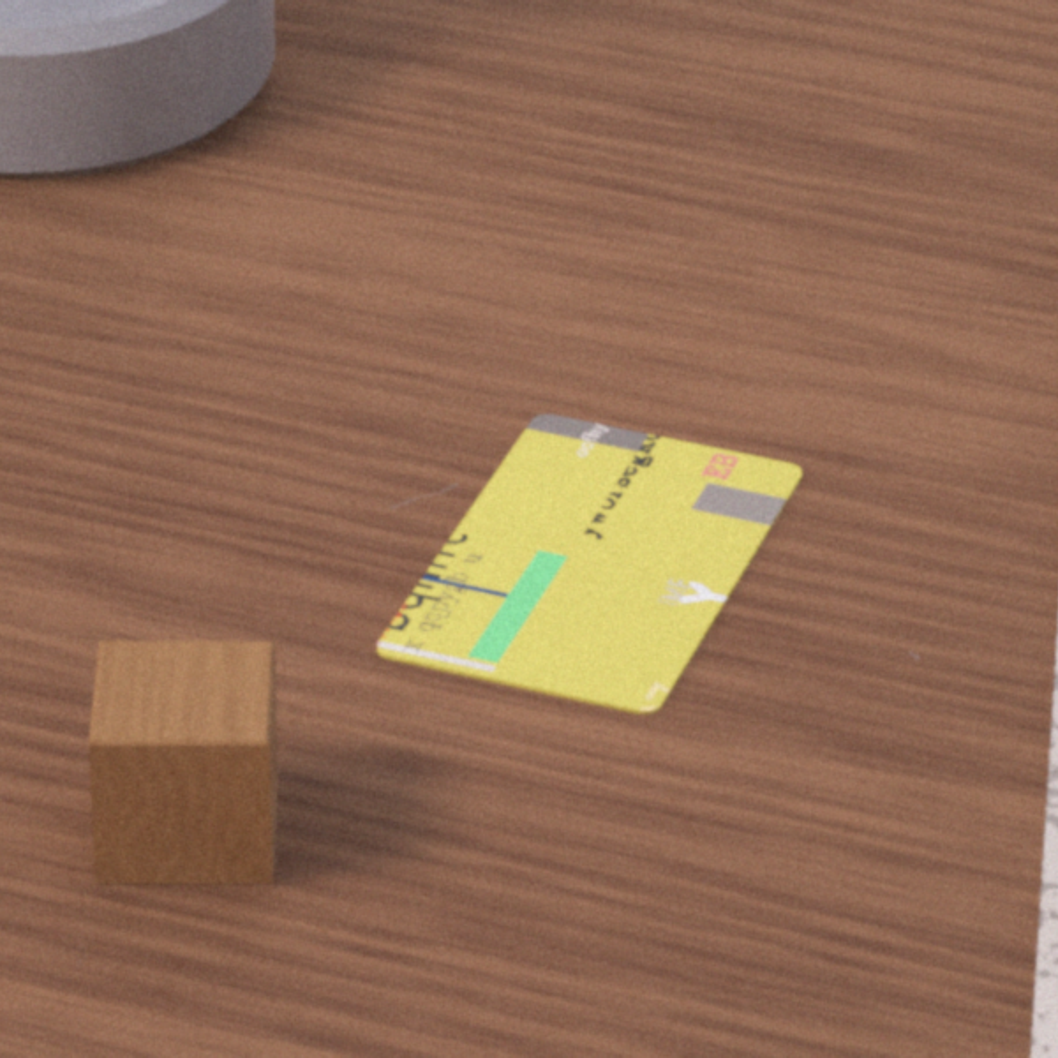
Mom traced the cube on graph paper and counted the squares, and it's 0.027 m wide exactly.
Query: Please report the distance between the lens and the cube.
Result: 0.843 m
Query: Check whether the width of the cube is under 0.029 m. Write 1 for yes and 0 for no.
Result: 1
